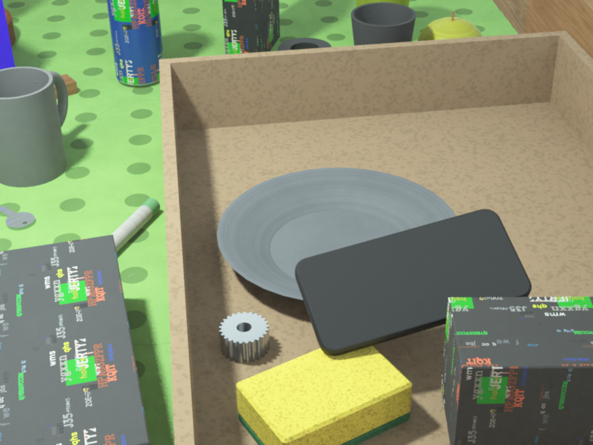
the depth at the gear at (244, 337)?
67.2 cm

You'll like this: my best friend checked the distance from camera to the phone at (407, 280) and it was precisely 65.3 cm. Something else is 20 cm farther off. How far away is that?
85.3 cm

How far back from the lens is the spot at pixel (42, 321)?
63.1 cm

